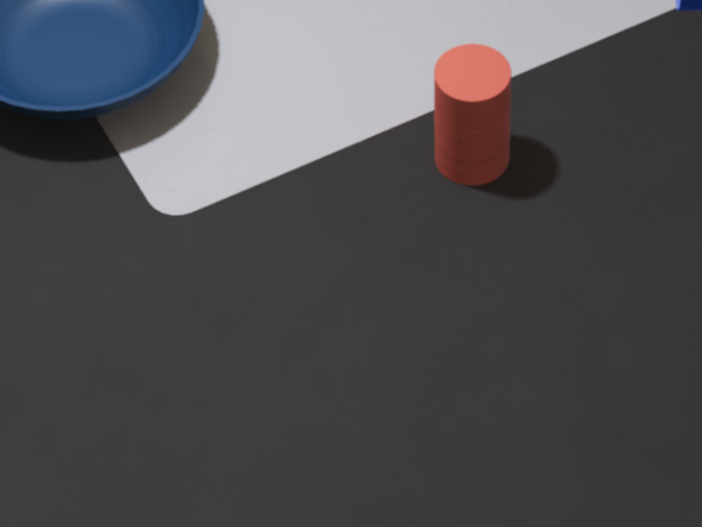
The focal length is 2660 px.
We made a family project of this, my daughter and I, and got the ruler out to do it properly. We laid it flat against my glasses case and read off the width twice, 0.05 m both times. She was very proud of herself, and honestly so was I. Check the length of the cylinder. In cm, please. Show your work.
Distance ≈ 138.6 cm
Endpoints: (472, 44), (472, 185)
Size in the image = 185 − 44 = 141 px
Real size = distance × size in the image ÷ focal length = 138.6 × 141 ÷ 2660 = 7.3 cm
